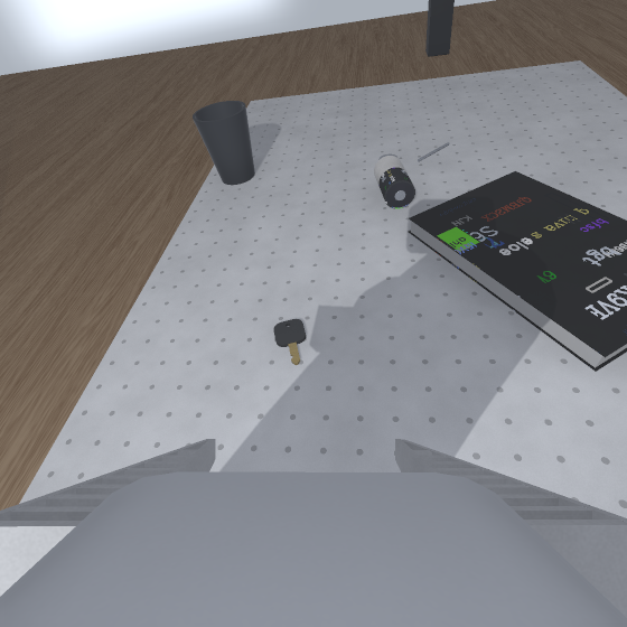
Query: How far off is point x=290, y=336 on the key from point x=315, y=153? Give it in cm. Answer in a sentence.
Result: Measured point to point, point x=290, y=336 on the key and point x=315, y=153 are 33.8 centimetres apart.
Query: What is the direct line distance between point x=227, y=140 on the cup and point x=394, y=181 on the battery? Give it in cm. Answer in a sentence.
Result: From point x=227, y=140 on the cup to point x=394, y=181 on the battery it is 21.2 centimetres.
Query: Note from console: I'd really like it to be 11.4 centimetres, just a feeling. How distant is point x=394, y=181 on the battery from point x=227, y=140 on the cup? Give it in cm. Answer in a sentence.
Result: The segment joining point x=227, y=140 on the cup and point x=394, y=181 on the battery has a length of 21.2 centimetres.
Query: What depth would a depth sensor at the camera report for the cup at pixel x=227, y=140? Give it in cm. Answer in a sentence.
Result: Along the camera's viewing axis, the cup at pixel x=227, y=140 is 46.9 centimetres out.
